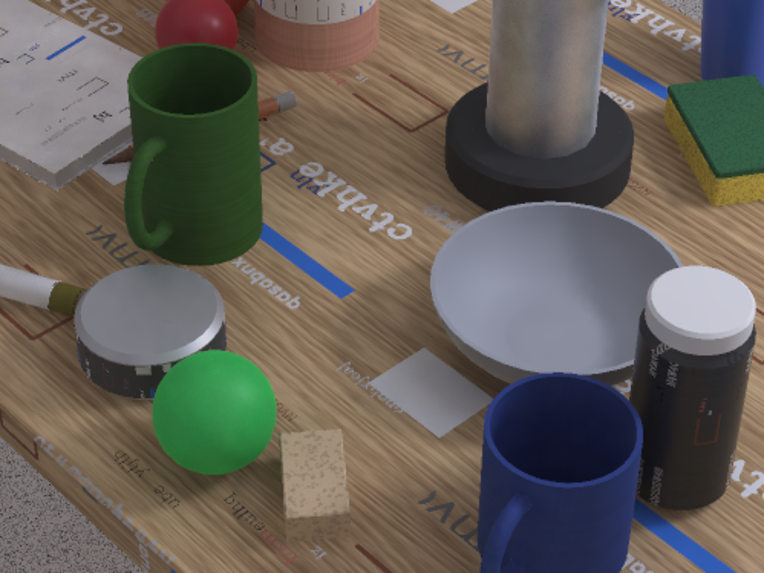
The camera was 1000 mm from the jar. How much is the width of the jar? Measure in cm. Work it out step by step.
Distance = 100.0 cm (from the question)
Opposite edges: (633, 381), (744, 395)
Span in the image = sqrt((744 - 633)**2 + (395 - 381)**2) = 112 px
Focal length ~ 1930 px
Physical span = distance * span in the image / focal length = 100.0 * 112 / 1930 = 5.8 cm
